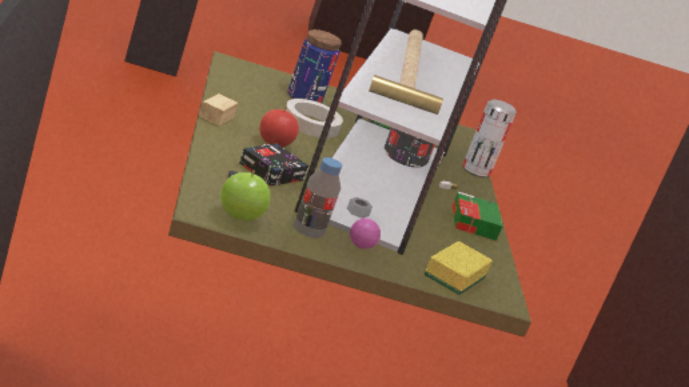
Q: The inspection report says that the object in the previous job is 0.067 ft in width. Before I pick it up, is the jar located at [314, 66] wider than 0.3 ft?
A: No.
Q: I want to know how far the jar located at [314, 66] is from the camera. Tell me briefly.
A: That's 7.6 ft.
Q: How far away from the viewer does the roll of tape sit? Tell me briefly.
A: The camera is 7.5 ft from the roll of tape.
